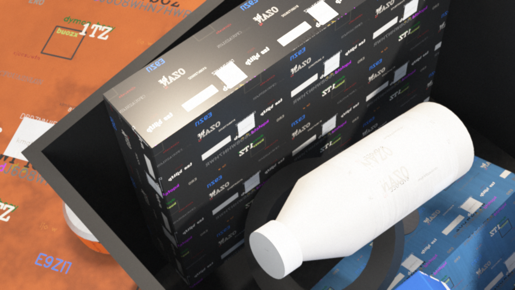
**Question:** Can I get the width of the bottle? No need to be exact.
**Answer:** The span of the bottle from edge to edge is 2 inches.

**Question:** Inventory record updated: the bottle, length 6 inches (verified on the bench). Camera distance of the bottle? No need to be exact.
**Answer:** Relative to the camera, the bottle sits at a depth of 19 inches.

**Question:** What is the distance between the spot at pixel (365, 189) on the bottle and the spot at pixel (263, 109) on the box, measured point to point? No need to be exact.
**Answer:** Between the spot at pixel (365, 189) on the bottle and the spot at pixel (263, 109) on the box, the distance is 3 inches.

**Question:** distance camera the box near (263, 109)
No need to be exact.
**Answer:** Measured from the camera, the box near (263, 109) is 20 inches away.

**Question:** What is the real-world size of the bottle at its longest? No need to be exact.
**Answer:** The longest visible dimension of the bottle is 6 inches.

